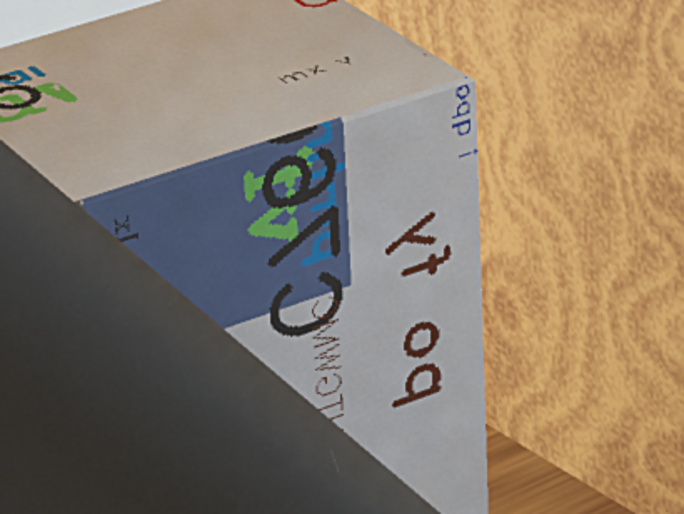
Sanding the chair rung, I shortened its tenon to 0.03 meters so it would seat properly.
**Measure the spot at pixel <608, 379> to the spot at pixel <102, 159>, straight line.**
about 0.2 meters

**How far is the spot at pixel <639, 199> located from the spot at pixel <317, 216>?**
about 0.15 meters

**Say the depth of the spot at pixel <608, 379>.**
about 0.76 meters

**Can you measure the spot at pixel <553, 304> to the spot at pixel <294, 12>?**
about 0.15 meters

